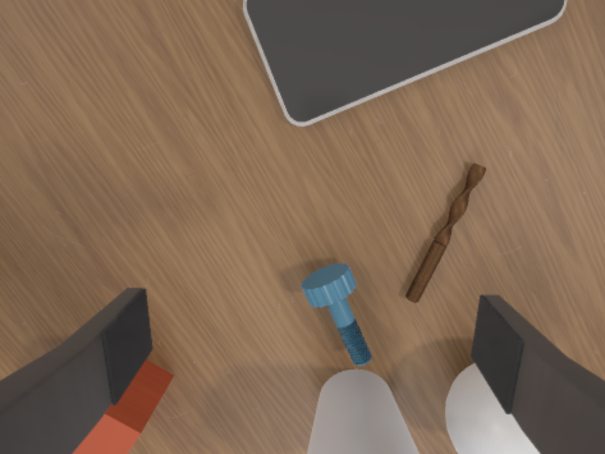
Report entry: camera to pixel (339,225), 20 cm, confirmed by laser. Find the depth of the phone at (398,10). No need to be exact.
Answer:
Around 17 cm.
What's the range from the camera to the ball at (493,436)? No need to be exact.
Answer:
Around 17 cm.
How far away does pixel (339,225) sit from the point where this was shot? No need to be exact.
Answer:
20 cm.
